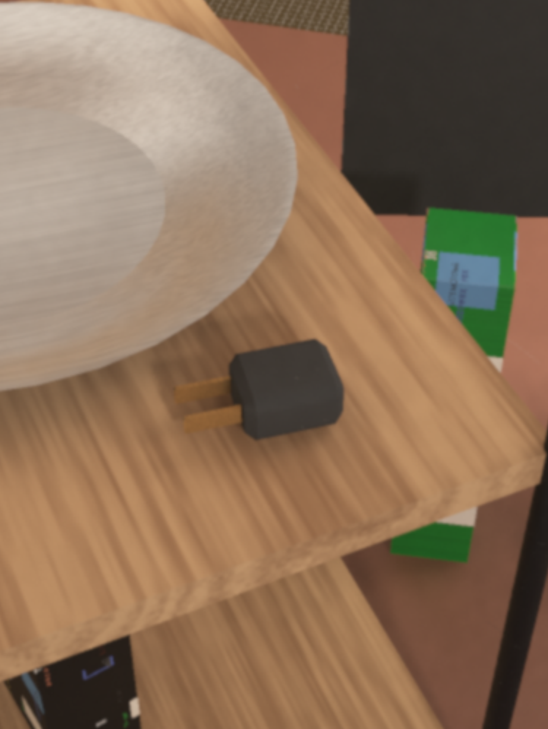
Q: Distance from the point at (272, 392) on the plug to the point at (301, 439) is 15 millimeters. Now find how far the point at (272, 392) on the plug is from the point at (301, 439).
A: It comes to 15 millimeters.
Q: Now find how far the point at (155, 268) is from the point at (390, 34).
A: Straight line: 153 millimeters.
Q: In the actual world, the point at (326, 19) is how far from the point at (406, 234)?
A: Straight line: 1361 millimeters.
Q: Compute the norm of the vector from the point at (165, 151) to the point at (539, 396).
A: 229 millimeters
